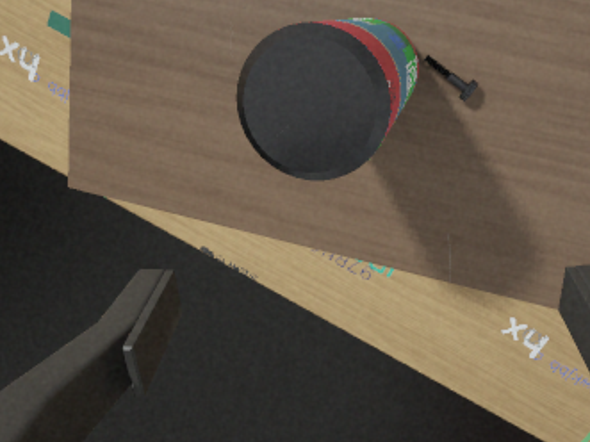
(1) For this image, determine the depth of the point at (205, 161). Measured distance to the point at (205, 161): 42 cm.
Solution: According to the information above, 42 cm.
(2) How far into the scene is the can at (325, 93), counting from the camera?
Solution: Depth: 21.5 cm.
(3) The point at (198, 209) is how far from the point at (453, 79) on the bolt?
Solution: I get 21.2 cm.
